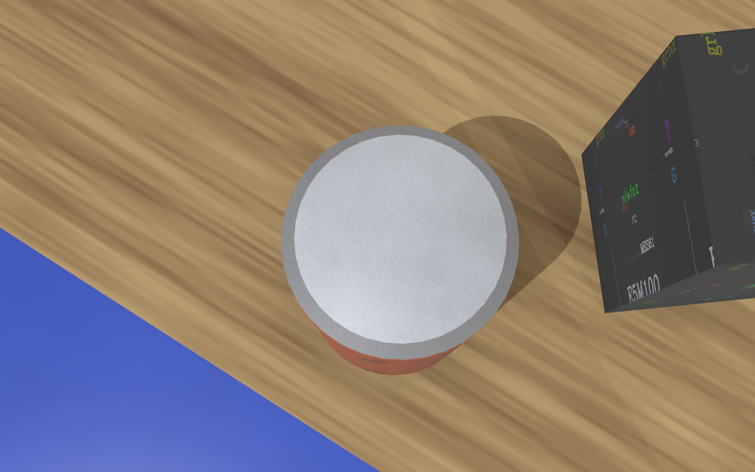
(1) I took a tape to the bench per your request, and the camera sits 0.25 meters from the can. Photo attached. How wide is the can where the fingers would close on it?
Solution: 0.066 meters.
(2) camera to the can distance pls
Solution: 0.25 meters.
